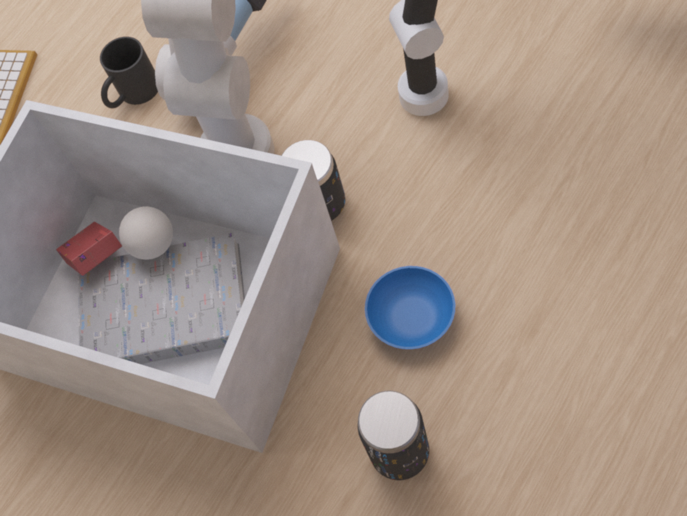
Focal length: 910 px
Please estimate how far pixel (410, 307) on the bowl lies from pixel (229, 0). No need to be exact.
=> 45 cm
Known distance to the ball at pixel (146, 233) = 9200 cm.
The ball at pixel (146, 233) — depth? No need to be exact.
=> I think there's been a mix-up: it looks like 120 cm, not 9200 cm.
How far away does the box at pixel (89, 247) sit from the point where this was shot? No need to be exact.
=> 122 cm
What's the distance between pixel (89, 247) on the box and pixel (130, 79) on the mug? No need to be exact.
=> 30 cm
